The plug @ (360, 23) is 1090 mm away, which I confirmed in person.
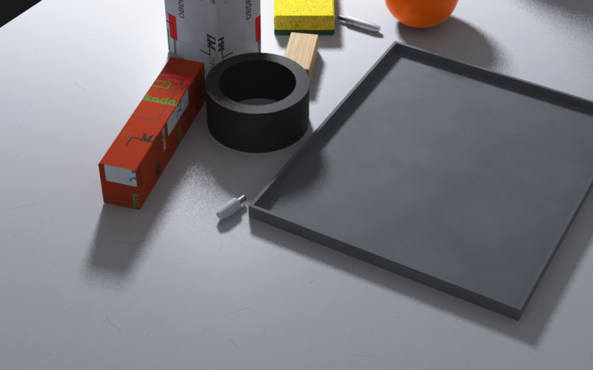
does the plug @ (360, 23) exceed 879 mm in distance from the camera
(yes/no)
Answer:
Yes.
